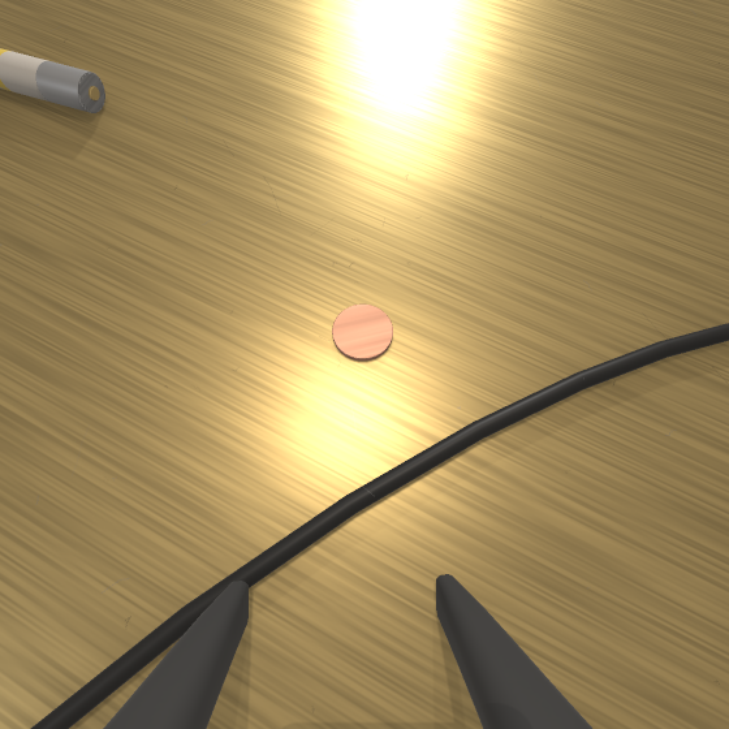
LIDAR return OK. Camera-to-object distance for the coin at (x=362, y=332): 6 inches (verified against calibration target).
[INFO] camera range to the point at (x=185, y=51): 8 inches
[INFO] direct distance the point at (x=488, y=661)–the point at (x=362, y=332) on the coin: 4 inches
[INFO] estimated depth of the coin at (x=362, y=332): 6 inches
